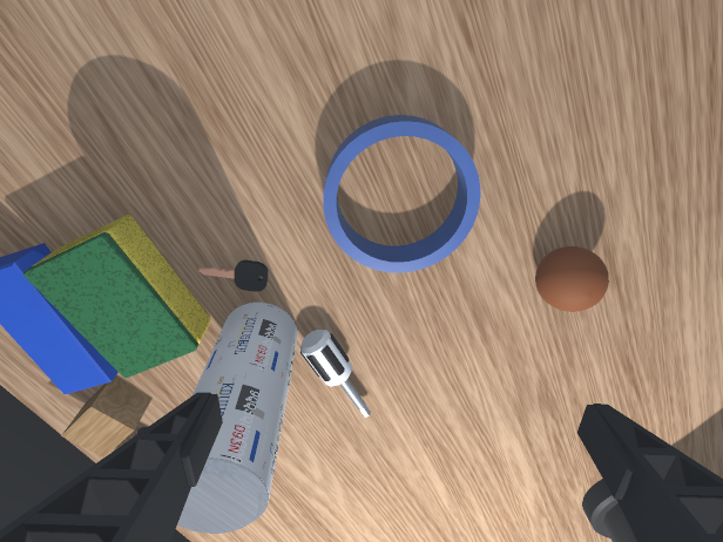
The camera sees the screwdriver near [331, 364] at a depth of 11 inches.
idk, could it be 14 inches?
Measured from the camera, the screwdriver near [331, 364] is 11 inches away.
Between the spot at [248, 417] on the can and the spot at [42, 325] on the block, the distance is 6 inches.
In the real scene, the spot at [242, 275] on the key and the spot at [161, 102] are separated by 4 inches, point to point.
